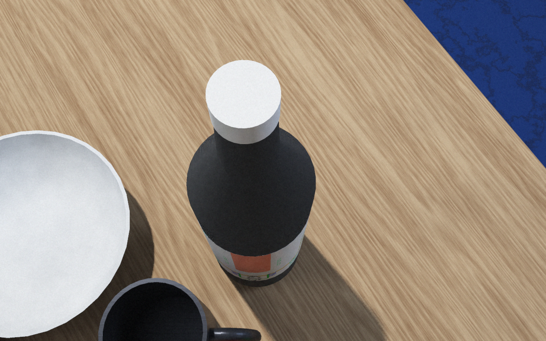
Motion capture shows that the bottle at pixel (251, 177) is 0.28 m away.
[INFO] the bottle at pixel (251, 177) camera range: 0.28 m
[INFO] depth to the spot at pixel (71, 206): 0.518 m
